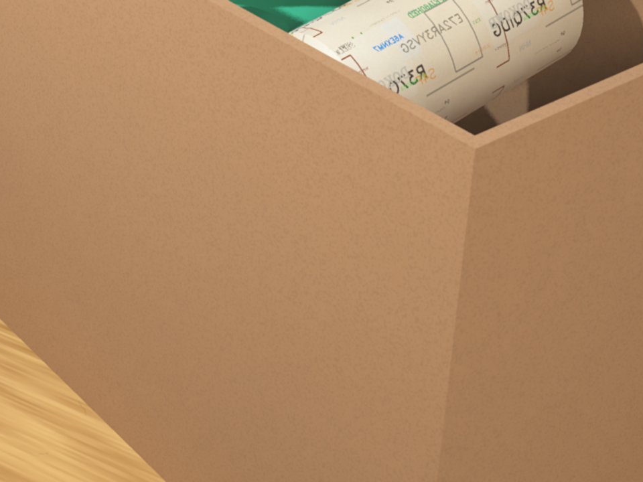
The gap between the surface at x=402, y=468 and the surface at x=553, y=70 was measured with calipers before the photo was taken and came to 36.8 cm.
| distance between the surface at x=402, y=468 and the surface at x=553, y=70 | 36.8 cm |
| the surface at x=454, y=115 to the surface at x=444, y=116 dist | 1 cm |
